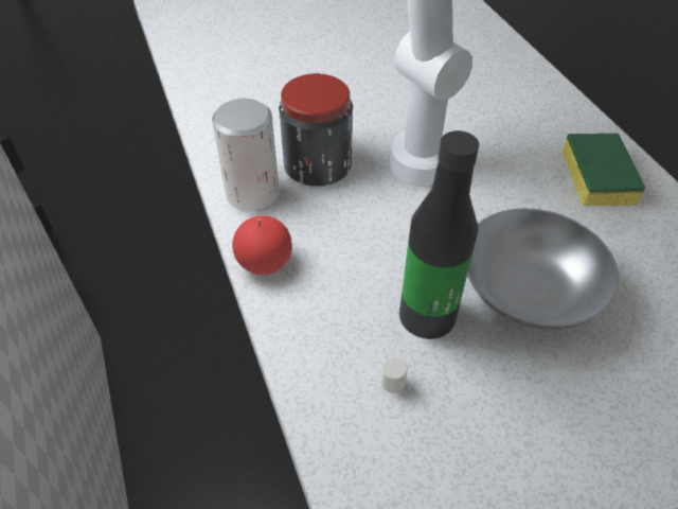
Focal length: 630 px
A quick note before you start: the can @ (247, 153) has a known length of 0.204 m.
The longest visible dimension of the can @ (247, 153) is 0.204 m.
